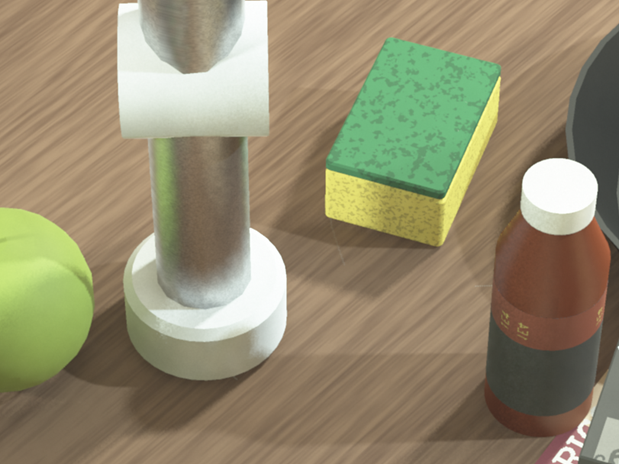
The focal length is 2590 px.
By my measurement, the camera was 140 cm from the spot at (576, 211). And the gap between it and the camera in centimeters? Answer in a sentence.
Along the camera's viewing axis, the spot at (576, 211) is 140 centimeters out.
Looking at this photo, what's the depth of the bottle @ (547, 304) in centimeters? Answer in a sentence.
The depth of the bottle @ (547, 304) is 143.7 centimeters.
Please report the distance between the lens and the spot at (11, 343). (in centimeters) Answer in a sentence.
The depth of the spot at (11, 343) is 148.4 centimeters.
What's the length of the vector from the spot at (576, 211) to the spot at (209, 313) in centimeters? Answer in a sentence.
The distance from the spot at (576, 211) to the spot at (209, 313) is 24.8 centimeters.
